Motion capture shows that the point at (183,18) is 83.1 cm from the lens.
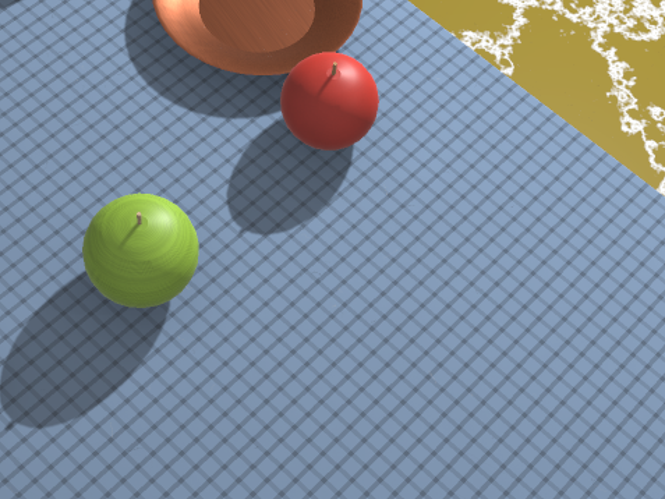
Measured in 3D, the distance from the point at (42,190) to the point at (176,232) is 10.9 cm.
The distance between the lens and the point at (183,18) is 83.1 cm.
